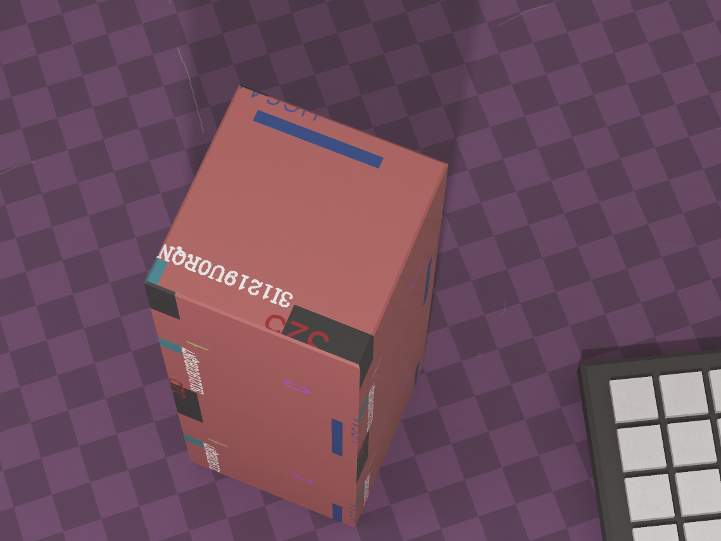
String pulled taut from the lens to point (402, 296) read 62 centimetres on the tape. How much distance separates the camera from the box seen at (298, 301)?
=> About 58.8 centimetres
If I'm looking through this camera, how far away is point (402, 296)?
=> 62 centimetres
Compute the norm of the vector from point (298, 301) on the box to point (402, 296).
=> About 4.5 centimetres
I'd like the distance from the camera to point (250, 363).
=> About 62.1 centimetres
